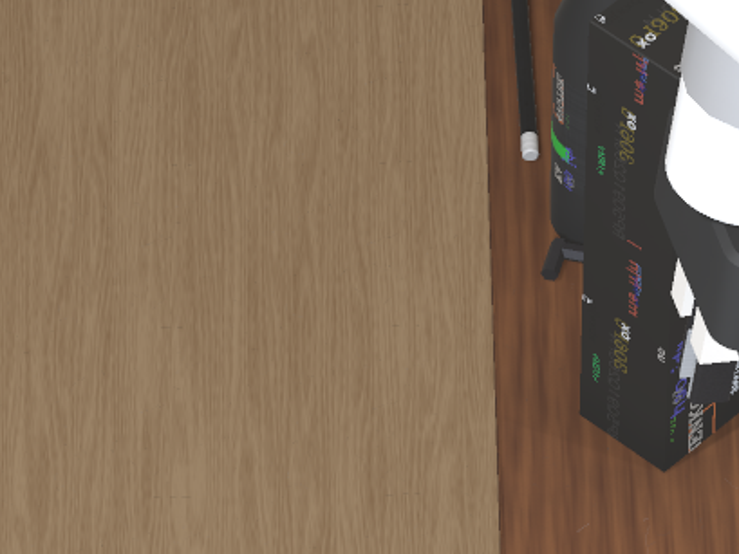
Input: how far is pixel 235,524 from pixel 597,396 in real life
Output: ~4 feet
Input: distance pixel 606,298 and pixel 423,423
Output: ~4.3 feet
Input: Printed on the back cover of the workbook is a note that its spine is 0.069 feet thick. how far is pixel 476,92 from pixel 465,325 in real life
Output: ~0.7 feet
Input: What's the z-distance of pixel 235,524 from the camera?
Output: ~17.6 feet
